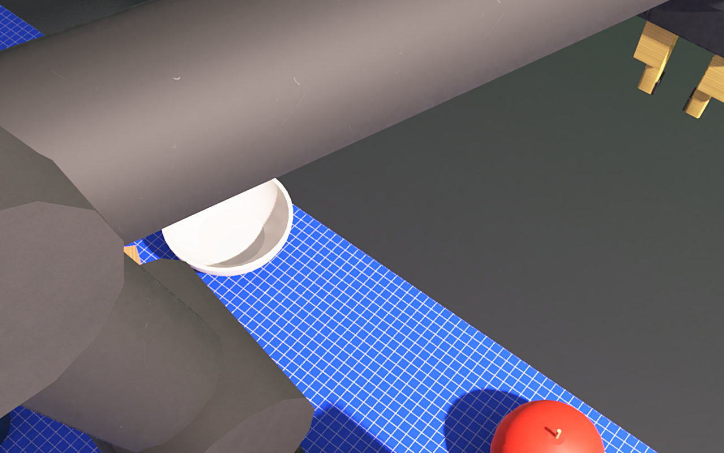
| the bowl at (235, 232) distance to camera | 83.7 cm |
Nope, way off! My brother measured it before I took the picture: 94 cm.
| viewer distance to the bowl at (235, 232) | 94 cm |
